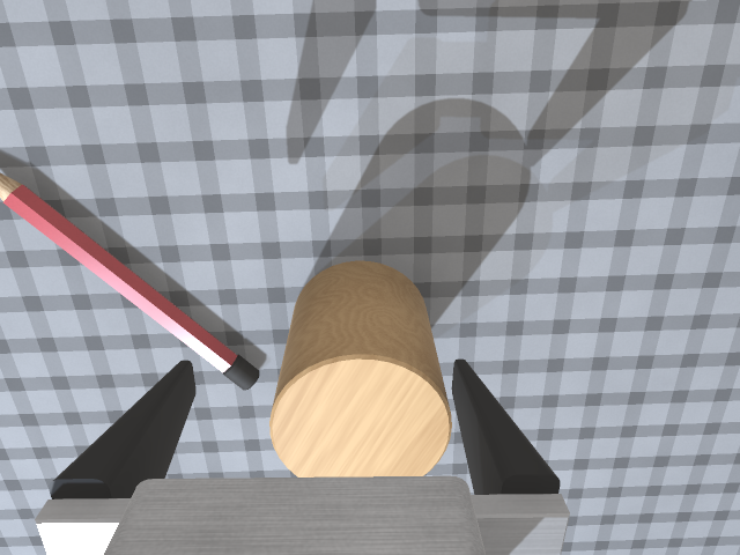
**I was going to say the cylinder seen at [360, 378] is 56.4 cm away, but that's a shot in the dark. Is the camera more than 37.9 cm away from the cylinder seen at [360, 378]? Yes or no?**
No

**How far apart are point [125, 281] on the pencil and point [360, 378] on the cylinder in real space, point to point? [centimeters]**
10.9 cm

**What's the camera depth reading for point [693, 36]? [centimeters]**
18.4 cm

